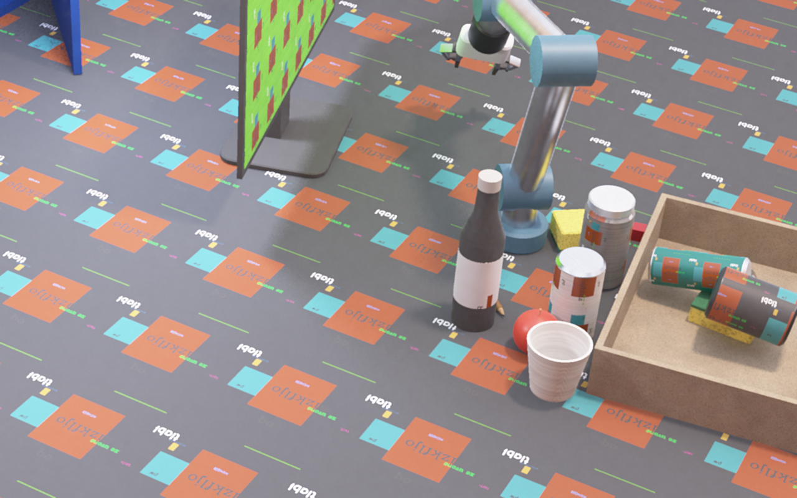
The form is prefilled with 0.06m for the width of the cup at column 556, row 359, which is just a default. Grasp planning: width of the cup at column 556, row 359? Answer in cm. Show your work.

Distance from the camera ≈ 202.4 cm
Edge pixels: (528, 361), (586, 361)
Size in pixels = 586 - 528 = 58 px
Focal length ≈ 1610 px
Real size = distance from the camera × size in pixels / focal length = 202.4 × 58 / 1610 = 7.3 cm
